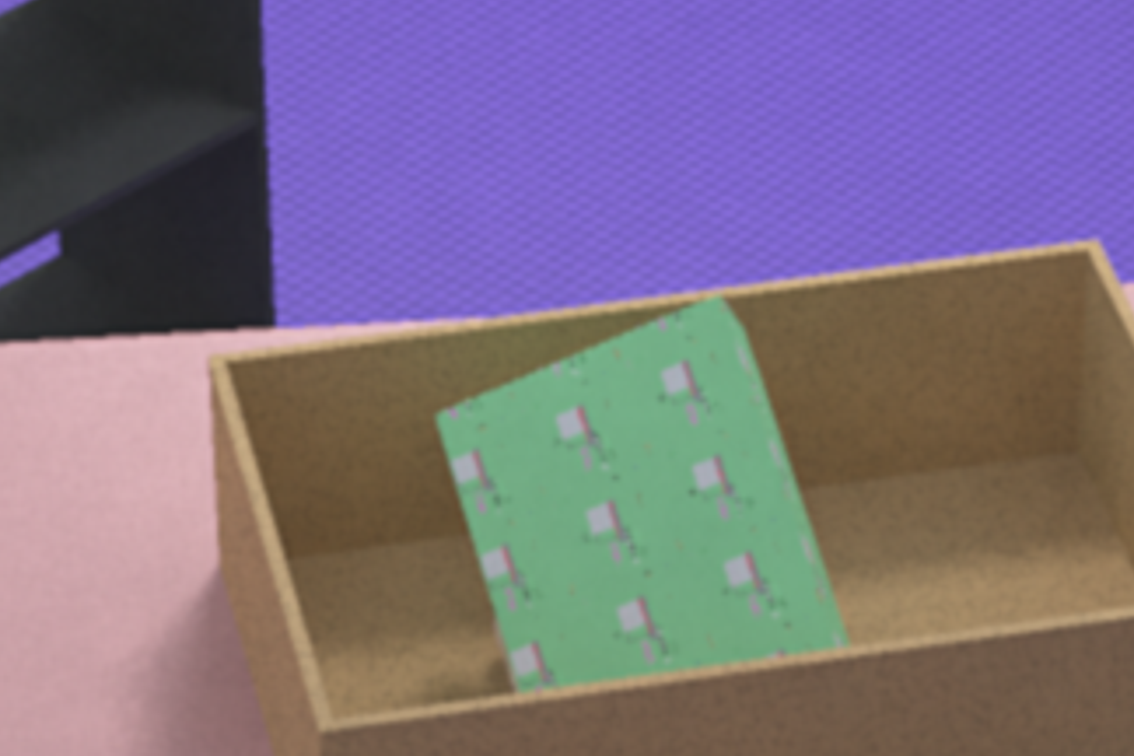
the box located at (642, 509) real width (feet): 0.7
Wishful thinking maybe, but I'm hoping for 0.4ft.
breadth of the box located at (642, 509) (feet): 0.7
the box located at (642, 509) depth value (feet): 13.2
